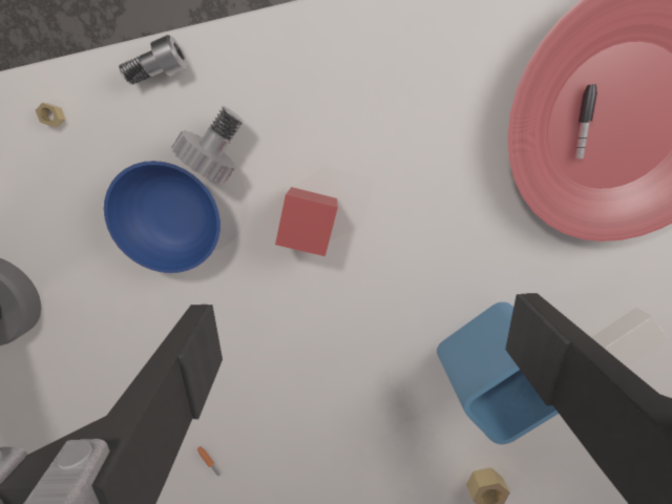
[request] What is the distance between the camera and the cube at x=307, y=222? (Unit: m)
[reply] About 0.282 m
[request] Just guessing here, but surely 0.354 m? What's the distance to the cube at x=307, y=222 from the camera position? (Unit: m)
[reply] About 0.282 m
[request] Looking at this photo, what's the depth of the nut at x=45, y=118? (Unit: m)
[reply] About 0.29 m
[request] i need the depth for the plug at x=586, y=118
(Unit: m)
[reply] About 0.287 m
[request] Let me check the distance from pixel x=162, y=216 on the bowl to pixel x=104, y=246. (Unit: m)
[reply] About 0.067 m
